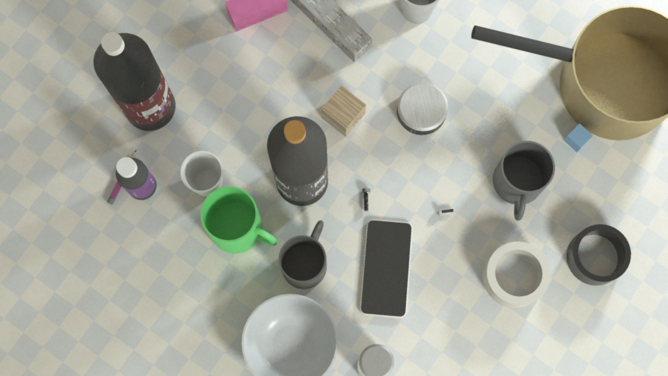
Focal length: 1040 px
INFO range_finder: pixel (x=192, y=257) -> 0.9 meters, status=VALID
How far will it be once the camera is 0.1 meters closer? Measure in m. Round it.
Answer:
0.8 meters
